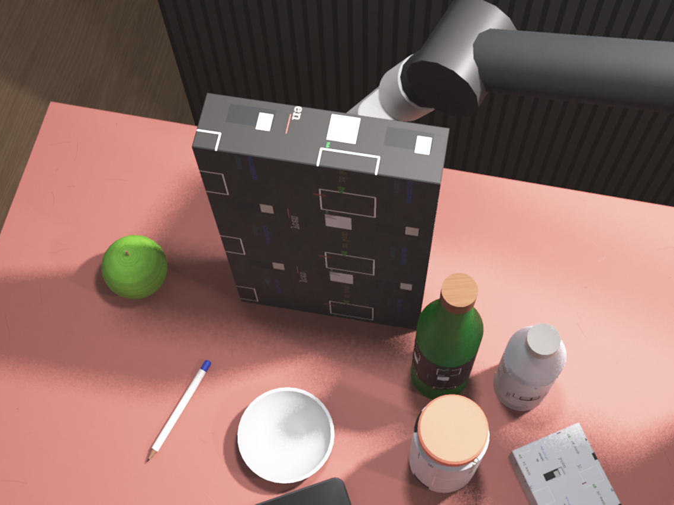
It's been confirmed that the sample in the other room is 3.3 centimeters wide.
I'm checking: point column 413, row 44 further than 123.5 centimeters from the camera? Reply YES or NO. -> YES
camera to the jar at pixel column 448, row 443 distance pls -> approx. 84.9 centimeters
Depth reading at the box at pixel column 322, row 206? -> approx. 79.9 centimeters
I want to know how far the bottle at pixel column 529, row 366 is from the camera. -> approx. 88.9 centimeters
